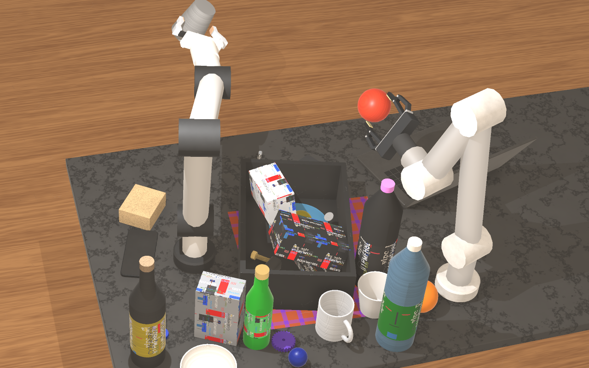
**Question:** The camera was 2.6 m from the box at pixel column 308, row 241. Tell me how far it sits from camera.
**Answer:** 2.6 m

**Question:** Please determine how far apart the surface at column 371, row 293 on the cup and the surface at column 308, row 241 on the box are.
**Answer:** 0.21 m

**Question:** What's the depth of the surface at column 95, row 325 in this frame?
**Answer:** 3.56 m

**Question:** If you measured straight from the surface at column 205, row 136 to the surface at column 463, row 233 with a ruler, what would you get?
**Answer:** 0.67 m

